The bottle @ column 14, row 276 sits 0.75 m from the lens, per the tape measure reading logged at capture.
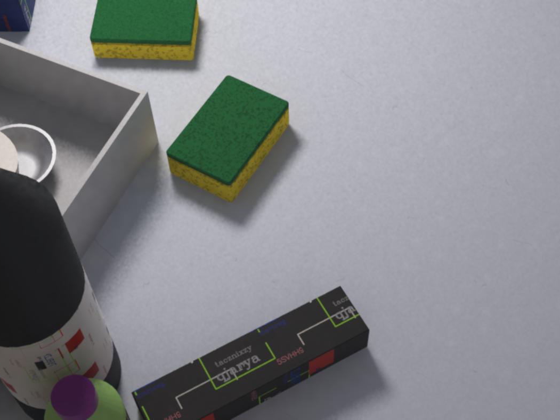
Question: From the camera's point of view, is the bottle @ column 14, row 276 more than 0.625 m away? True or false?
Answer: True.

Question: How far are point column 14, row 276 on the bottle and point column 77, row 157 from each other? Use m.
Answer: Approximately 0.458 m.

